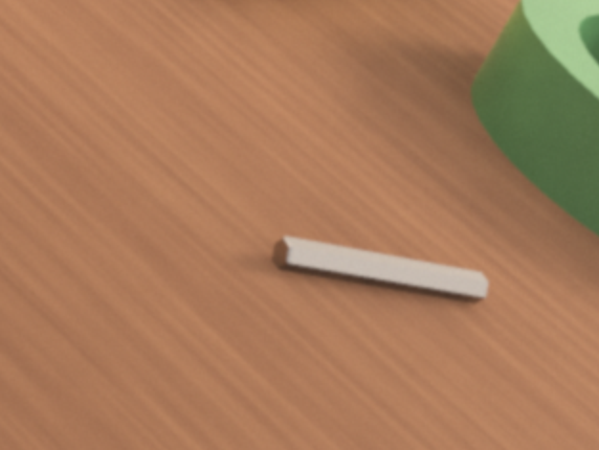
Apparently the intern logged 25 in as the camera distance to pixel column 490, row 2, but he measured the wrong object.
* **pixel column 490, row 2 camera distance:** 22 in
